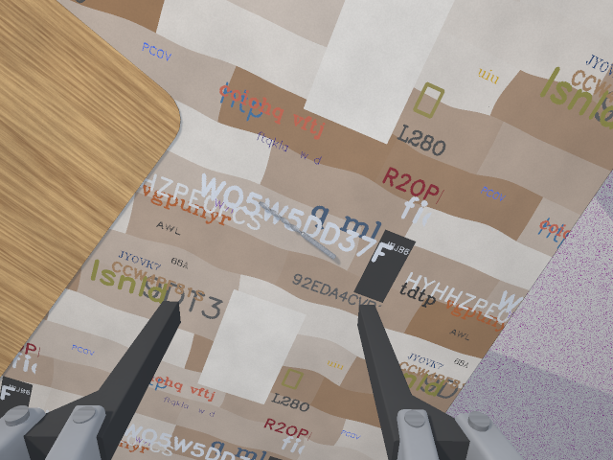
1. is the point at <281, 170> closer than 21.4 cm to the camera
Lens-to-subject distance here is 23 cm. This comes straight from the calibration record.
no
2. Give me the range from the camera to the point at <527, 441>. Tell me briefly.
141.1 cm.
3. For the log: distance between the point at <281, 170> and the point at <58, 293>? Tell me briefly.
I get 17.1 cm.
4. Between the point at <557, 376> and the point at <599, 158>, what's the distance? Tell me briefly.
138.2 cm
